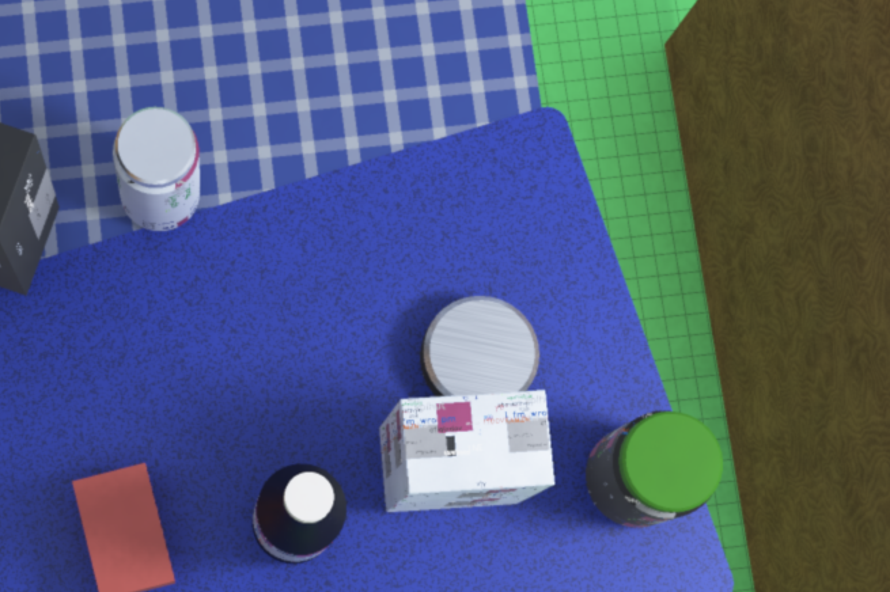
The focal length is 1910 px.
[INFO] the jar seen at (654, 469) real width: 0.07 m
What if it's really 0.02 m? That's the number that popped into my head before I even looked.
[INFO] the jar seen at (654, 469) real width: 0.07 m
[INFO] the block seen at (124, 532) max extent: 0.09 m
